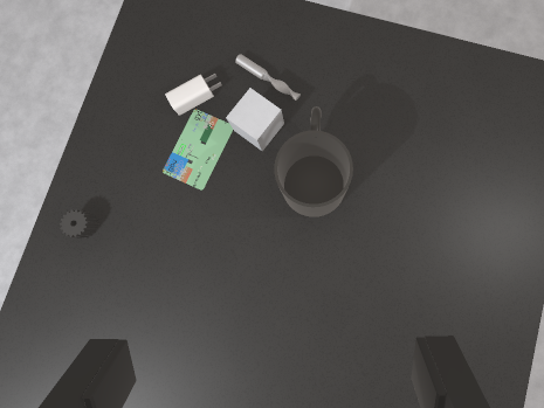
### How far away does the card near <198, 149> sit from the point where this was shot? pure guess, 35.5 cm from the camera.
Roughly 45.6 cm.

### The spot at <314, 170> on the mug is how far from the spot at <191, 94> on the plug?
Roughly 16.5 cm.

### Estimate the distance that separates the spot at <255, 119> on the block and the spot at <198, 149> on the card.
Roughly 8.7 cm.

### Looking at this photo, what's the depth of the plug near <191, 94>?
Roughly 44.2 cm.

